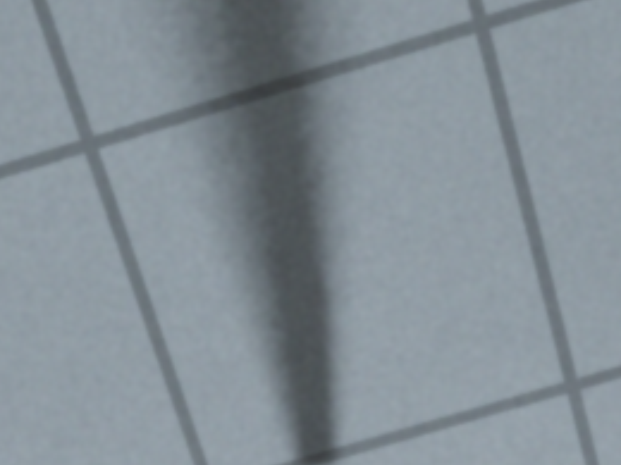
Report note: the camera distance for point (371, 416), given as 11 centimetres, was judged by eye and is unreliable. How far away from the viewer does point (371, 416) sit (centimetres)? About 13.4 centimetres
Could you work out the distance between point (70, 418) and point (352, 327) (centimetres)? About 2.6 centimetres
